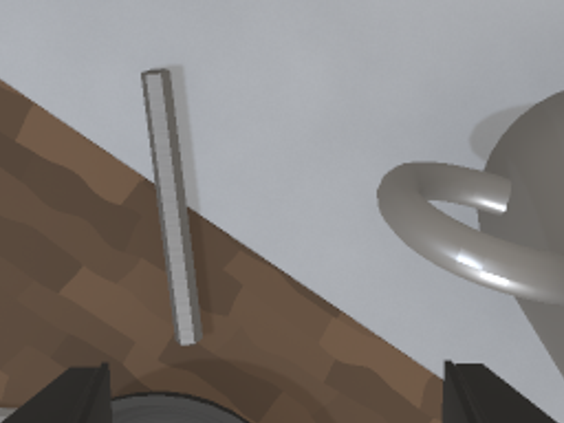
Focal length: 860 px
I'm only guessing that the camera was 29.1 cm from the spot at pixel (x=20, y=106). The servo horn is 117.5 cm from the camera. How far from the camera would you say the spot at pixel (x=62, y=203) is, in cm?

Its depth is about 25.2 cm.

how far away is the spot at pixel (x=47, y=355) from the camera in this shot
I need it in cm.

Its depth is about 26.8 cm.

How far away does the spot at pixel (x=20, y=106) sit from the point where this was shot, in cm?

It's roughly 24.3 cm from the lens.

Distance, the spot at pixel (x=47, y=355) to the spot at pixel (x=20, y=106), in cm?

Looks like 7.7 cm.

